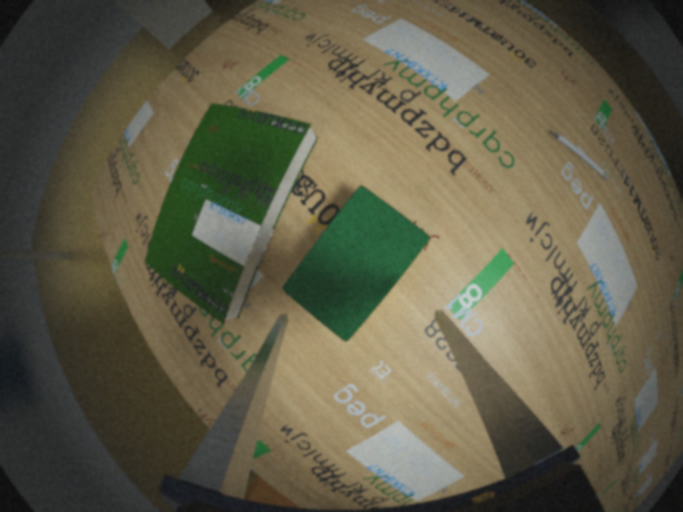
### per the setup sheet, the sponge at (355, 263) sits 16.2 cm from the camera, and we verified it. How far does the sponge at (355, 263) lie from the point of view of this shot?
16.2 cm.

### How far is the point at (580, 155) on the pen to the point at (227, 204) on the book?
35.3 cm.

